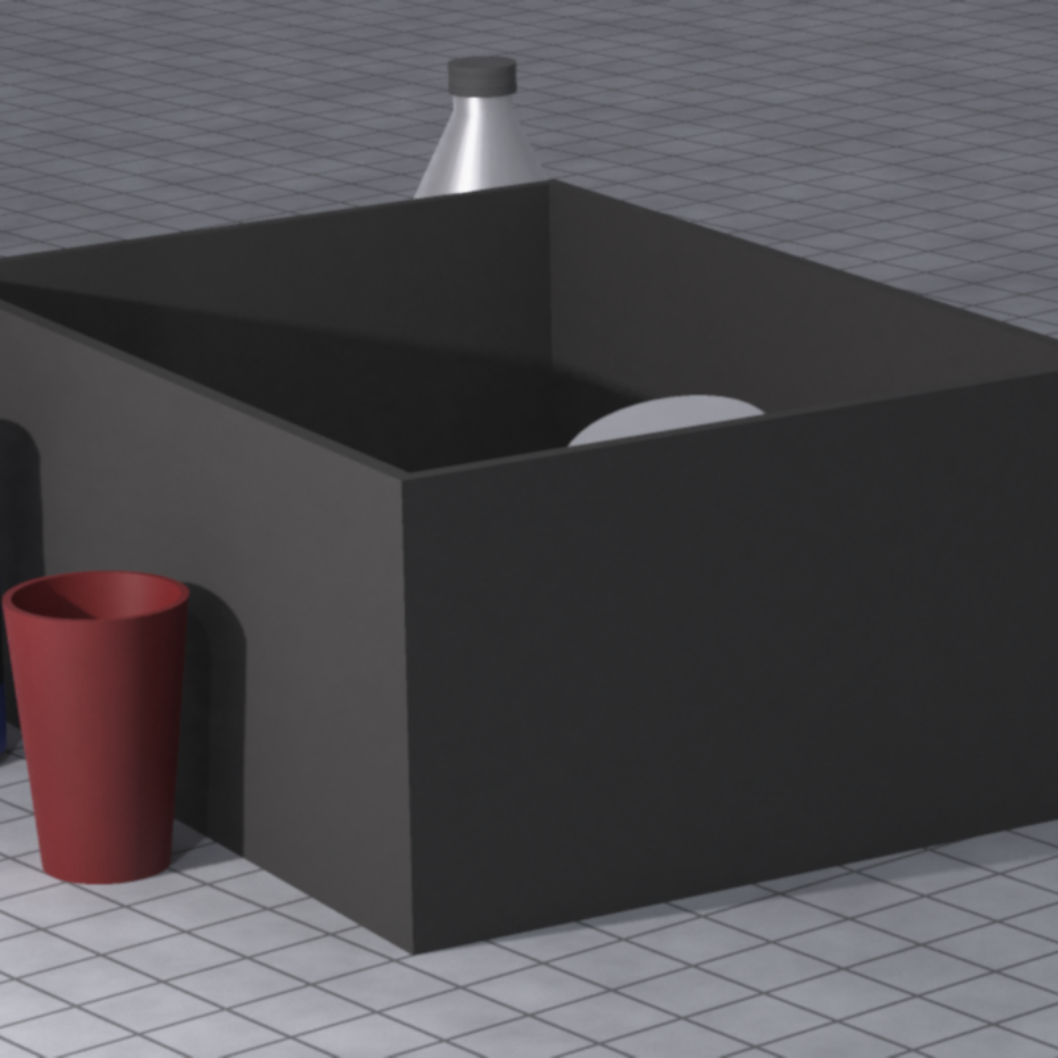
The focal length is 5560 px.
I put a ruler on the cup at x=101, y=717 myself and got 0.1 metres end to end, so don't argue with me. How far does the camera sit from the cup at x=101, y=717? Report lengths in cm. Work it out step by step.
Actual span ≈ 10.0 cm (from the question)
Edges: (95, 571), (95, 884)
Span in pixels = 884 − 571 = 313 px
Distance from the camera = focal length × actual span / span in pixels = 5560 × 10.0 / 313 = 177.6 cm
